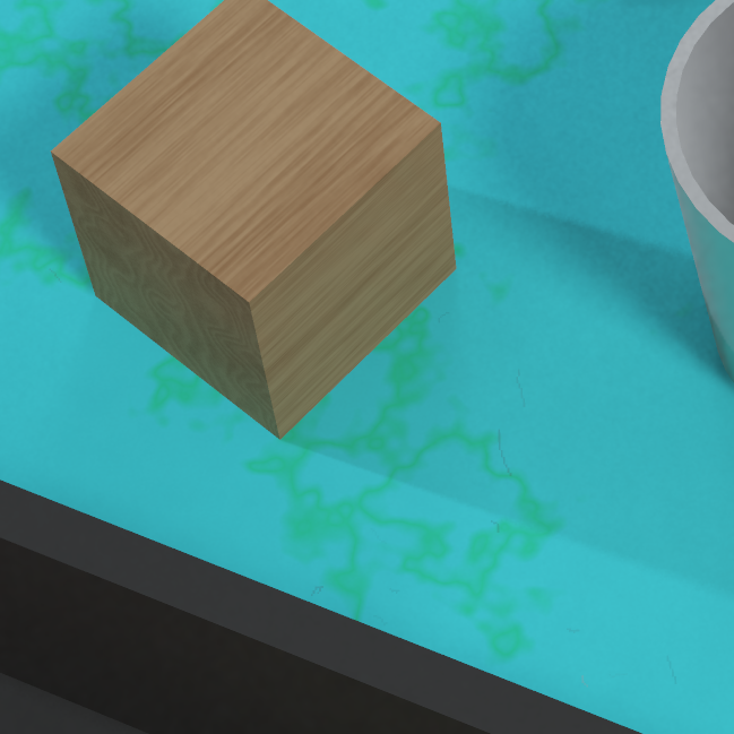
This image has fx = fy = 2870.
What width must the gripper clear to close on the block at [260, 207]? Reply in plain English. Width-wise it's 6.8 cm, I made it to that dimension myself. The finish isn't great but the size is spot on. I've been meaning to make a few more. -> The span of the block at [260, 207] from edge to edge is 6.8 cm.
